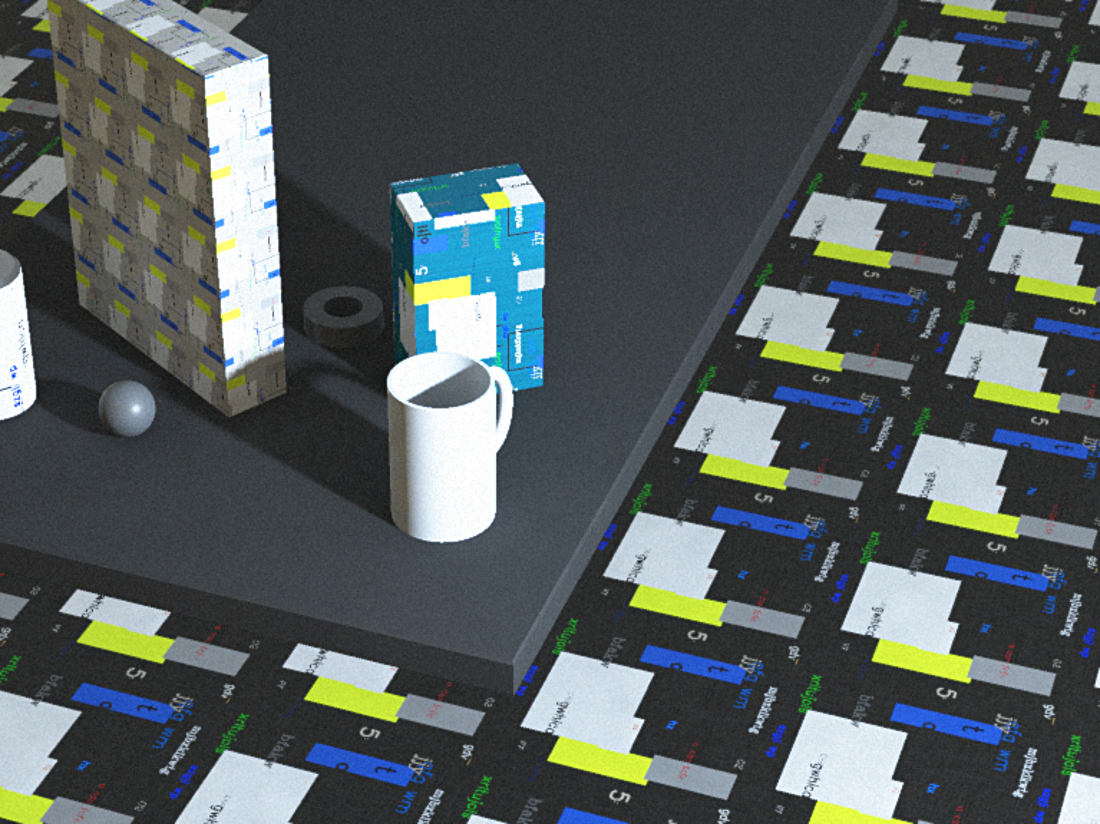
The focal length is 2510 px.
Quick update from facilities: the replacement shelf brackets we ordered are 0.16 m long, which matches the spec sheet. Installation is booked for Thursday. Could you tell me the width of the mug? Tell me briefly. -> Something like 0.08 m.
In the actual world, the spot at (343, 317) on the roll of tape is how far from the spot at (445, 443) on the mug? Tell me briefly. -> Straight line: 0.29 m.
